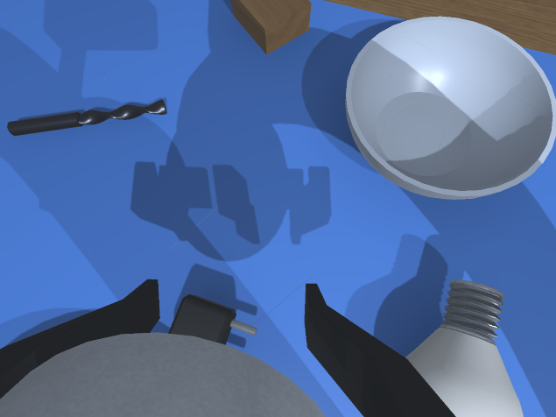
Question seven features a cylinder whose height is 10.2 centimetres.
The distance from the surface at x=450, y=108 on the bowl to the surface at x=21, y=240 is 30.3 centimetres.
